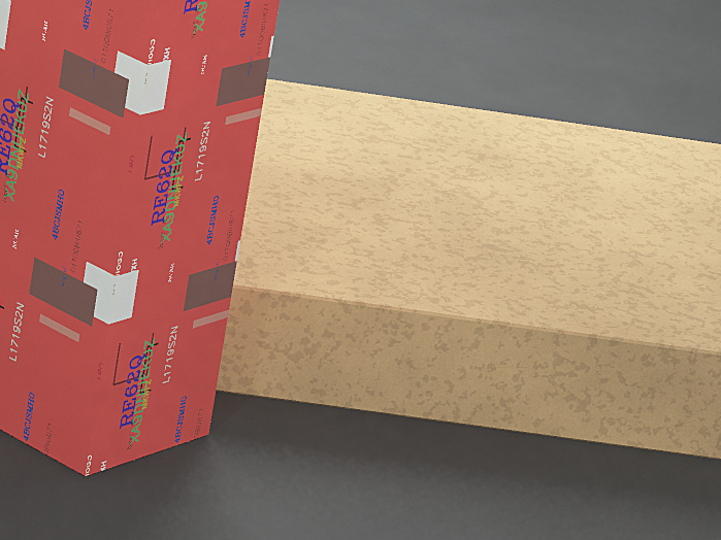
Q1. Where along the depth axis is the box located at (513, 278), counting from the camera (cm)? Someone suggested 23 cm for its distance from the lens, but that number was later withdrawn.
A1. 129

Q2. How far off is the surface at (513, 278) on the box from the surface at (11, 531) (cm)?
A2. 21.6

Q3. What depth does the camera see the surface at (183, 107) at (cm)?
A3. 116

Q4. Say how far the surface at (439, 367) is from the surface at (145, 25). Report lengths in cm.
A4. 18.1

